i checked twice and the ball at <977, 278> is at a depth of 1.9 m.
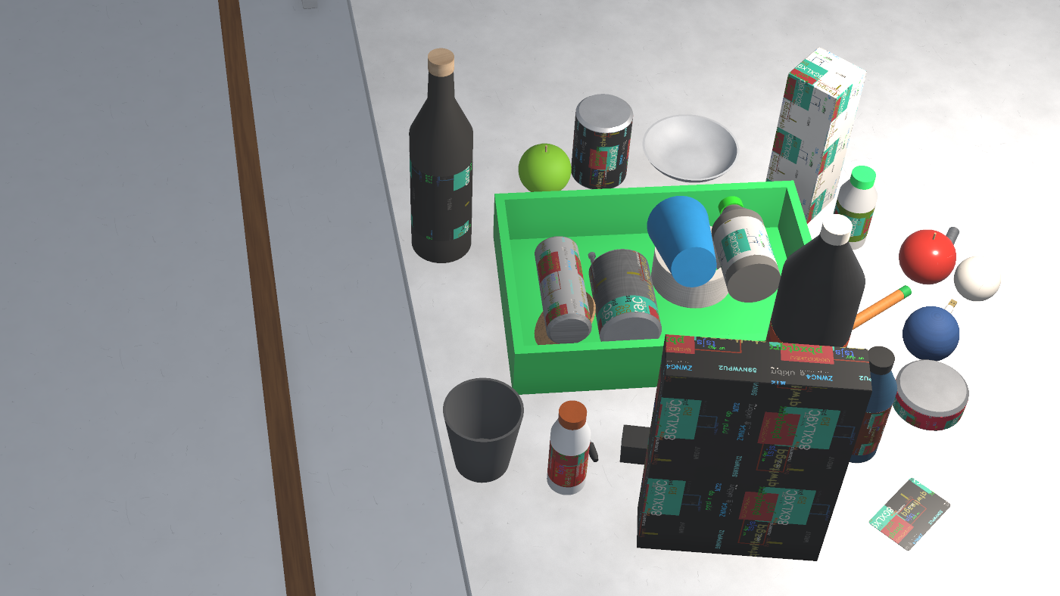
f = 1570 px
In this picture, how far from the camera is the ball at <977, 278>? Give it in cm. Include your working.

Distance from the camera ≈ 190.0 cm, as given
Answer: 190.0 cm
